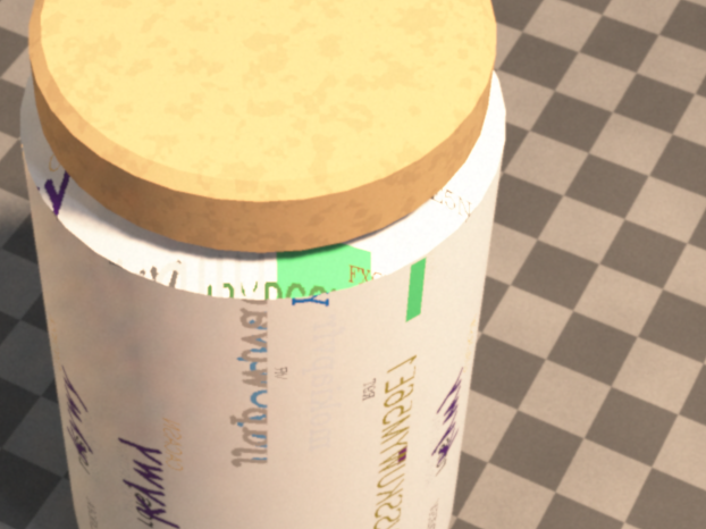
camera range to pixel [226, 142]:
27 centimeters
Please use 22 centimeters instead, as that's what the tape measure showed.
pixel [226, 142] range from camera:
22 centimeters
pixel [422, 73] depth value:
23 centimeters
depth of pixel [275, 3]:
23 centimeters
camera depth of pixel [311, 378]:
24 centimeters
